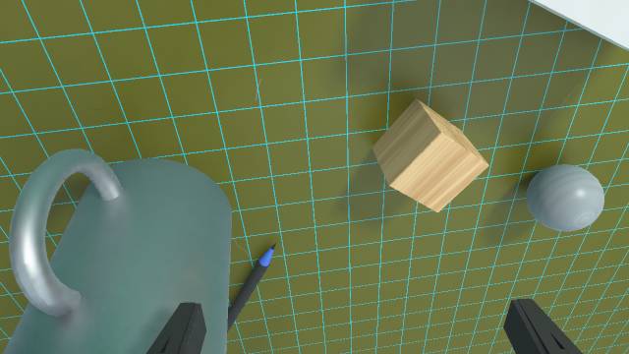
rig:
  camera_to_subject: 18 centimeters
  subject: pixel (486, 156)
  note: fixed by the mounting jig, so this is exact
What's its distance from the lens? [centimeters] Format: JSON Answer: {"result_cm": 18}
